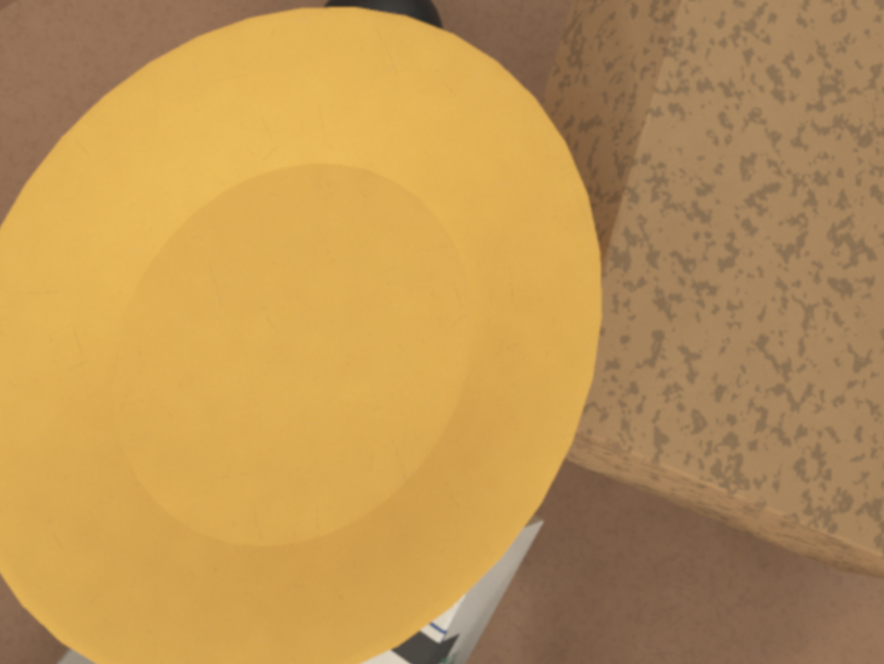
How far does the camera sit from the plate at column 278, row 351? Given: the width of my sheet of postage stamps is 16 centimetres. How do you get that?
Actual size: about 18.4 cm
Opposite edges: (23, 605), (532, 96)
Size in the image = sqrt((532 - 23)^2 + (605 - 96)^2) = 720 px
Focal length: about 2420 px
Depth = focal length * actual size / size in the image = 2420 * 18.4 / 720 = 61.8 cm
